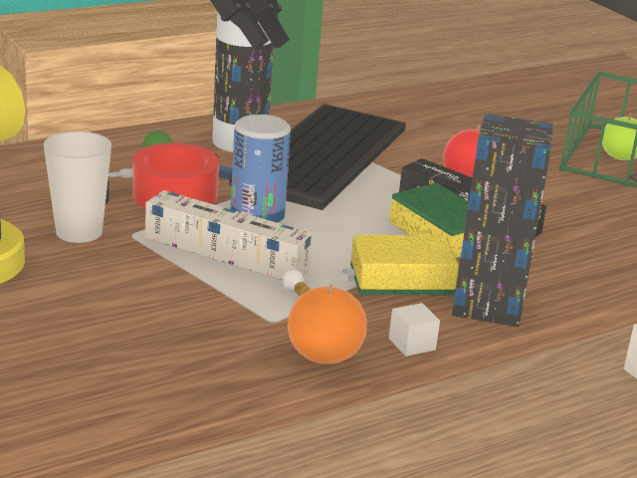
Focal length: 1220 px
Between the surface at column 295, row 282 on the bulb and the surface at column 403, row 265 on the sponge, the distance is 0.12 meters.
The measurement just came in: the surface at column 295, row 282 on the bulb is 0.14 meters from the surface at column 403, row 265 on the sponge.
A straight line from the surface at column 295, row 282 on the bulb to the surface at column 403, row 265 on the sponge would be 0.14 meters long.
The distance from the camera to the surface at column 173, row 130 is 1.99 meters.
